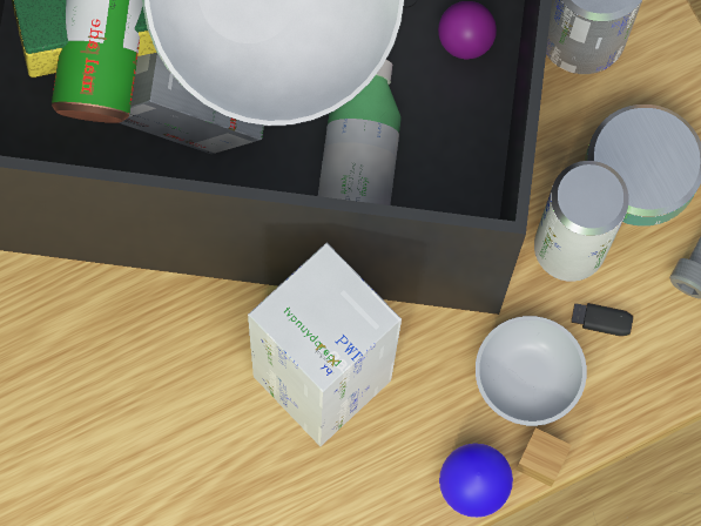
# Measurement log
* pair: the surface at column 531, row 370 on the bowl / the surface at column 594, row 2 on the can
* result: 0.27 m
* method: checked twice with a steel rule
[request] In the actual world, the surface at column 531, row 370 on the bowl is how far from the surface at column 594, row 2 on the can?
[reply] 0.27 m.
